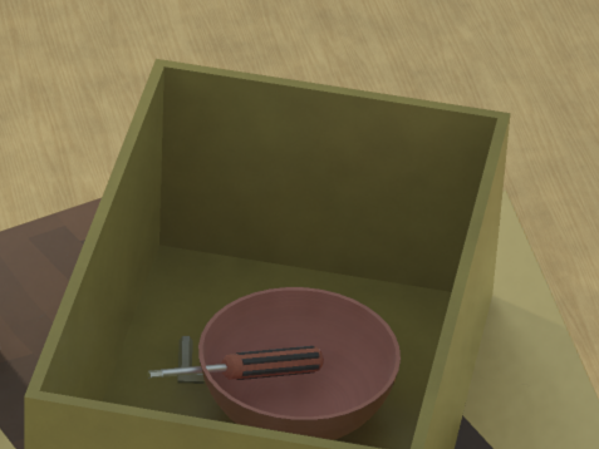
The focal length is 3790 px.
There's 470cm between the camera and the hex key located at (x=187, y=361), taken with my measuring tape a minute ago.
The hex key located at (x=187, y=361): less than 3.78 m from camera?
no
